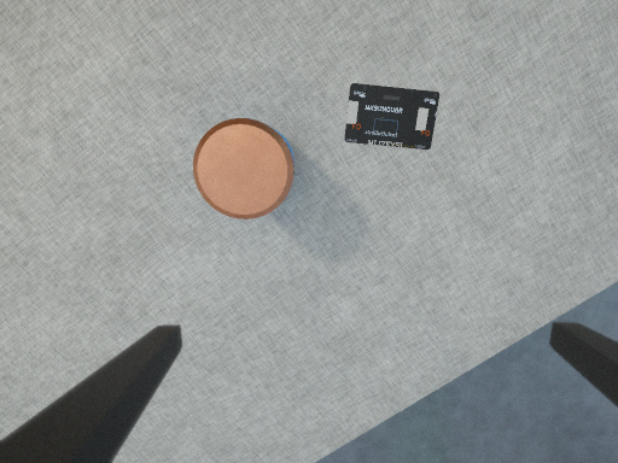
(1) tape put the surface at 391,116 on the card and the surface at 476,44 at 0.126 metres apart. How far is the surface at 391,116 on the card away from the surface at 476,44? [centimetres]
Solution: 12.6cm
